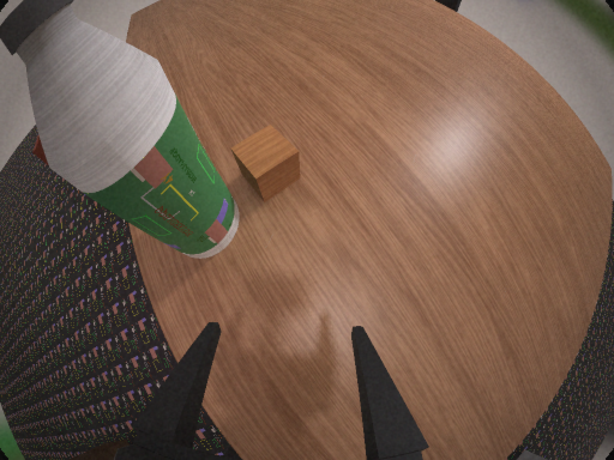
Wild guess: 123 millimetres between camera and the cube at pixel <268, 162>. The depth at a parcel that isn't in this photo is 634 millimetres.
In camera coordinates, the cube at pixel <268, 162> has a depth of 172 millimetres.
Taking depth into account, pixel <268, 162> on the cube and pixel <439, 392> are 242 millimetres apart.
